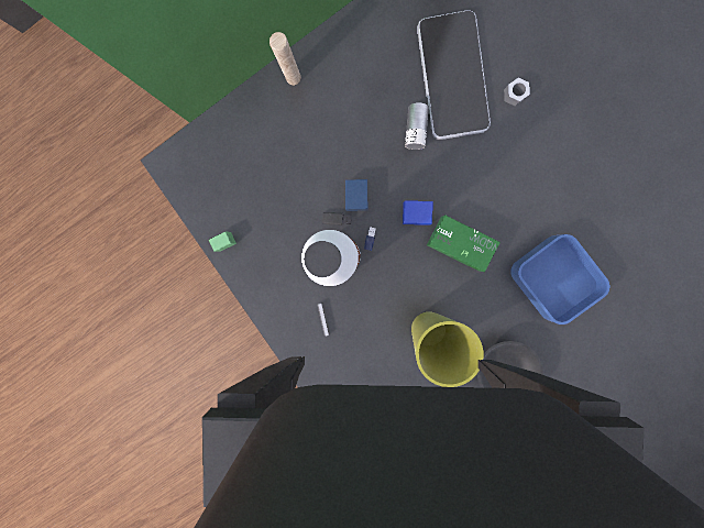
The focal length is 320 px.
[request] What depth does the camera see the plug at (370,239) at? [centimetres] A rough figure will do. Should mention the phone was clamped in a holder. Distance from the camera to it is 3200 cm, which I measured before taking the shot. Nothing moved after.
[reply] It looks closer to 42 cm, so I'd double-check that 3200 cm.
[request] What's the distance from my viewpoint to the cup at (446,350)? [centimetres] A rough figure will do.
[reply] ~40 cm
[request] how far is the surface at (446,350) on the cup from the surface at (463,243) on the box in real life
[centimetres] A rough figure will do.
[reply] ~14 cm
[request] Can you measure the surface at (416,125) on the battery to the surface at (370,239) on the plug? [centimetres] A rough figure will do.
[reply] ~15 cm
